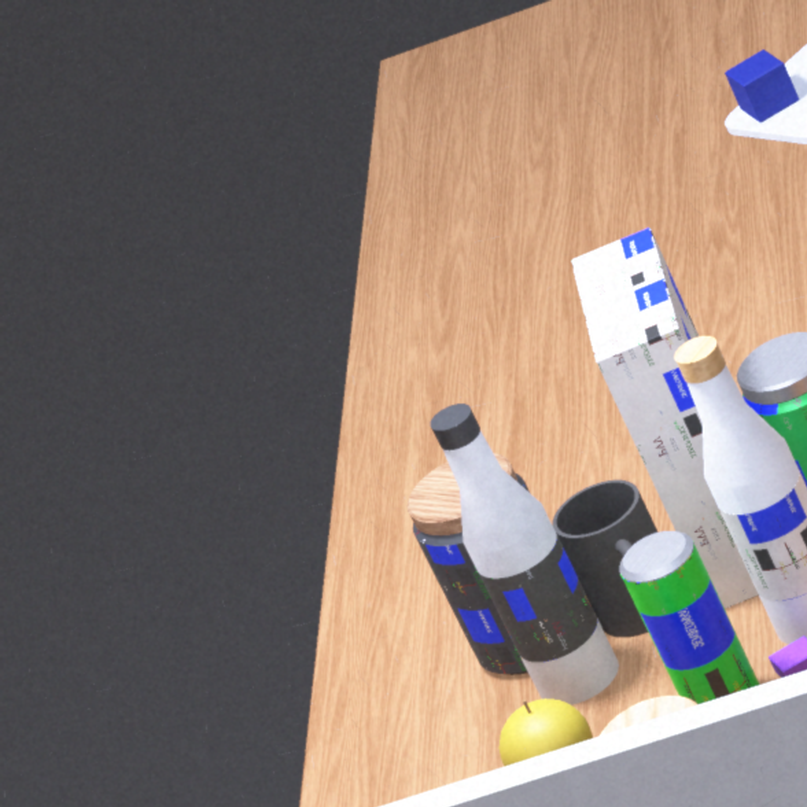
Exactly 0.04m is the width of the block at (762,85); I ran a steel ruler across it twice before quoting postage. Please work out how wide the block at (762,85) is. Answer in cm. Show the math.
Real span ≈ 4.0 cm (your figure)
No estimate is needed, so the answer is 4.0 cm.
